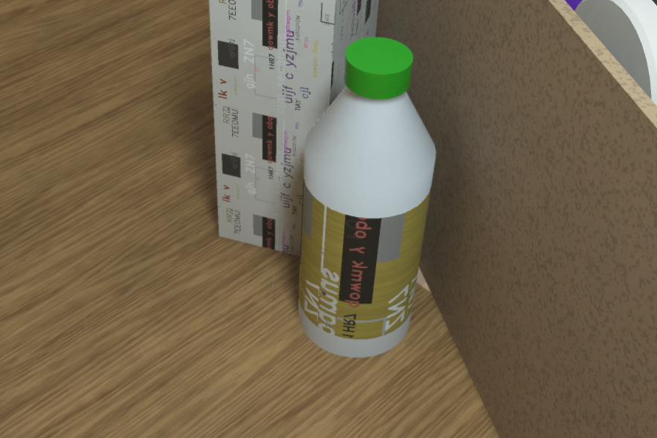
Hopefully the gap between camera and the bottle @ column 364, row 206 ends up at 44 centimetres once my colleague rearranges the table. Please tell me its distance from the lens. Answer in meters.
0.442m
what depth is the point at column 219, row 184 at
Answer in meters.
0.55m
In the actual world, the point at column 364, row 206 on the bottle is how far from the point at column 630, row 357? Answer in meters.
0.145m
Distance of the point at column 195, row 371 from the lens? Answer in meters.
0.503m
